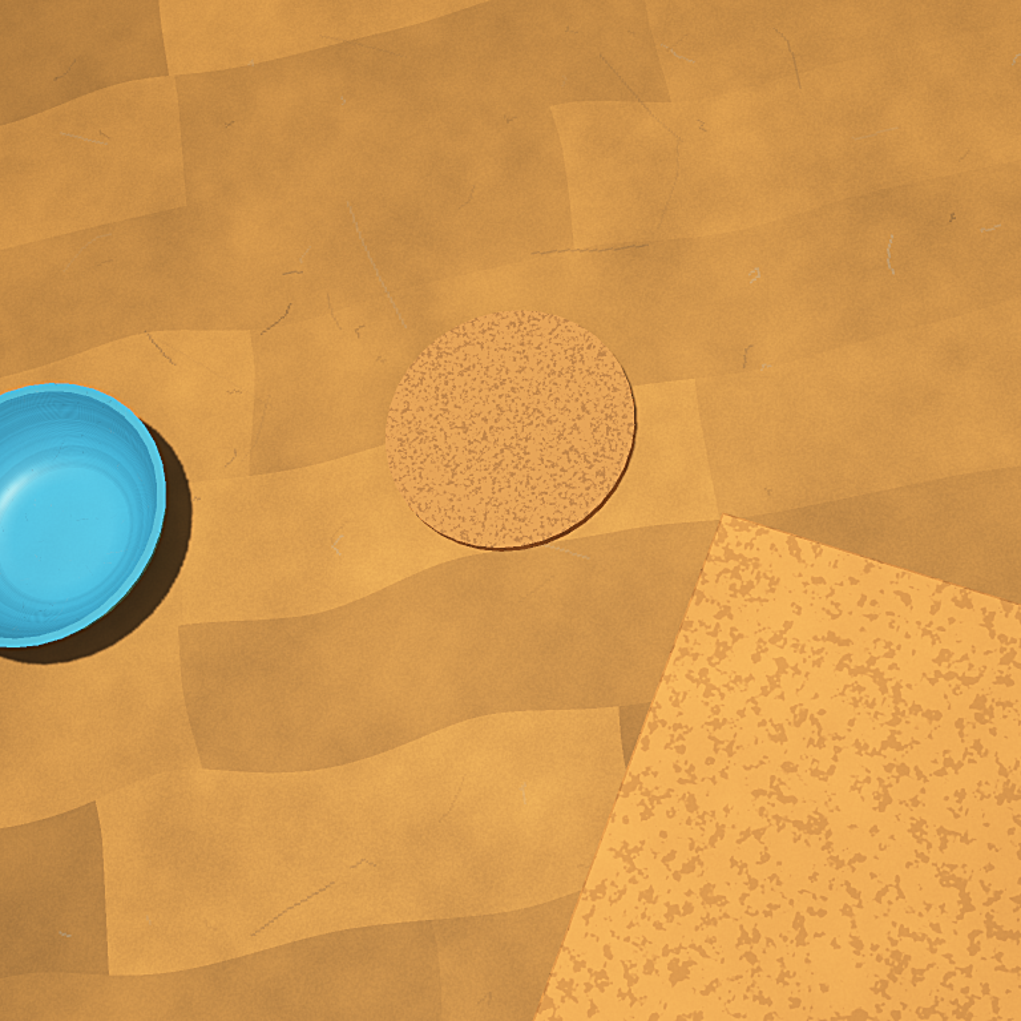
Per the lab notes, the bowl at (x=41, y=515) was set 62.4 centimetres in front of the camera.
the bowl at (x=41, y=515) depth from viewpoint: 62.4 centimetres
